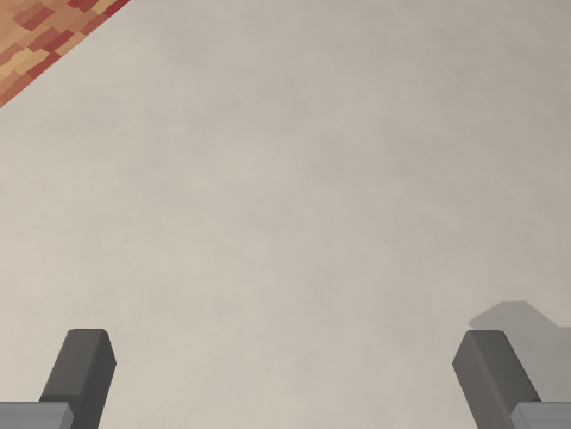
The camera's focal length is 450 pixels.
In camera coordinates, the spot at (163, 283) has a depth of 0.26m.
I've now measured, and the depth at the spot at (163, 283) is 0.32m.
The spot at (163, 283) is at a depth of 0.32m.
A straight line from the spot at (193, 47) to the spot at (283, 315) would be 0.26m long.
